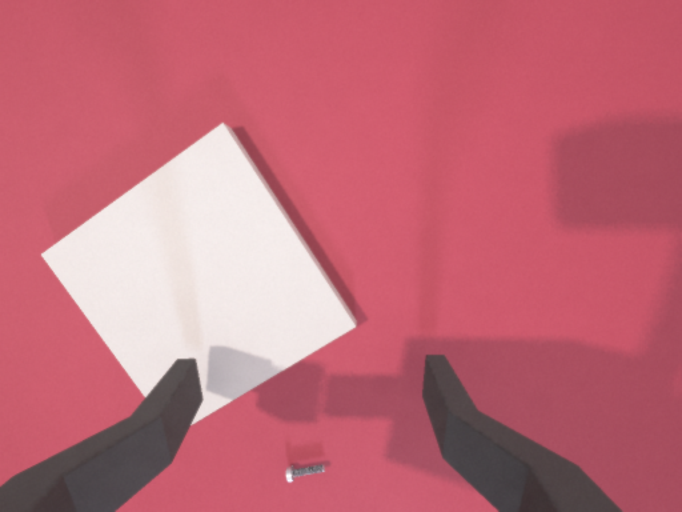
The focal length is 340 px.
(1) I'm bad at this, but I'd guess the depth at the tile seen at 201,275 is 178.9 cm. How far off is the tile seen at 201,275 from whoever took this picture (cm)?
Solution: 13 cm.
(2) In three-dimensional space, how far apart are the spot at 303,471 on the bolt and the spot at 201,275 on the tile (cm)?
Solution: 9.2 cm.
